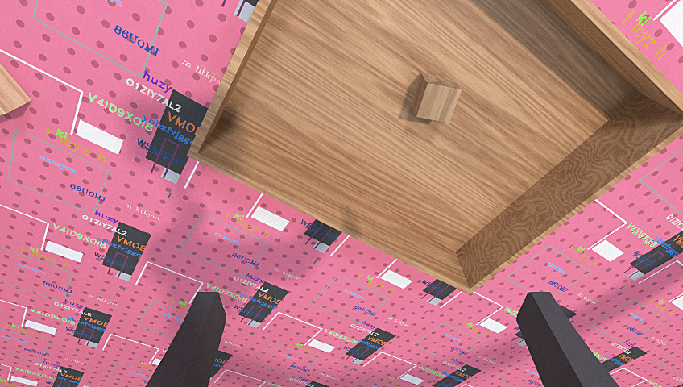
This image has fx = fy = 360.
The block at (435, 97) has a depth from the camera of 0.243 m.
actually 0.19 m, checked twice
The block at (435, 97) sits 0.19 m from the camera.
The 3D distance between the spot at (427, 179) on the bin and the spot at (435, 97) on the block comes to 0.068 m.
